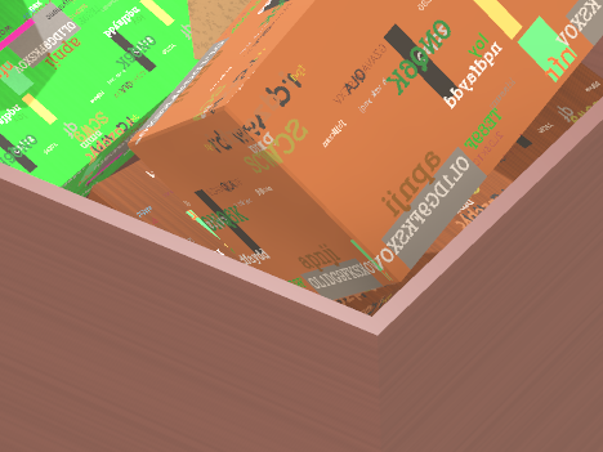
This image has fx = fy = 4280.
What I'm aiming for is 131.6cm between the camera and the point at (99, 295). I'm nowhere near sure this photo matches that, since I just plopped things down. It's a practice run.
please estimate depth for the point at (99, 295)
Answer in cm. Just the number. 111.8
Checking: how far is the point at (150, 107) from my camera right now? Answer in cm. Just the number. 136.6
